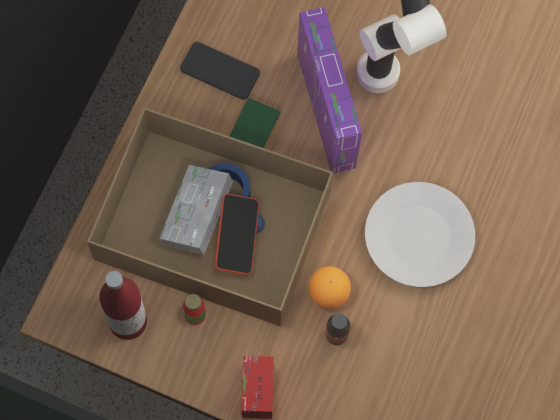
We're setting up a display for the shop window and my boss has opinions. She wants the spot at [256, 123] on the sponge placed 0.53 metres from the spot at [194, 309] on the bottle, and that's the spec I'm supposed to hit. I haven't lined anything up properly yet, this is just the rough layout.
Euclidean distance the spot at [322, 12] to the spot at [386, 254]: 0.5 metres
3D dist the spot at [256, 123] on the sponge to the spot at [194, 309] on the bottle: 0.43 metres
